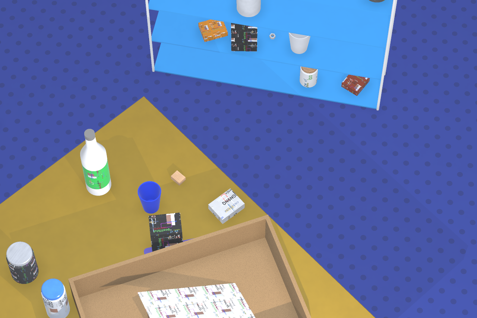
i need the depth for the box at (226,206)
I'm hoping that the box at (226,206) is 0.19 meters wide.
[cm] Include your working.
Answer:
Real span ~ 9.2 cm
Opposite edges: (214, 214), (238, 197)
Apparent span = sqrt((238 - 214)**2 + (214 - 197)**2) = 29 px
Focal length ~ 1420 px
Depth = focal length * real span / apparent span = 1420 * 9.2 / 29 = 450.5 cm
